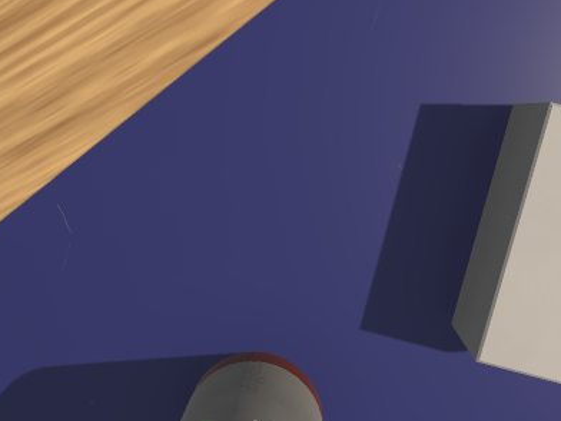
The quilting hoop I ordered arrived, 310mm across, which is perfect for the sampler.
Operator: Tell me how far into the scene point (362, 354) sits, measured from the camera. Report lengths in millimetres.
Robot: 379
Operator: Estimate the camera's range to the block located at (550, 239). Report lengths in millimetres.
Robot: 311
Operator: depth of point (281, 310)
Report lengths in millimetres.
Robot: 379
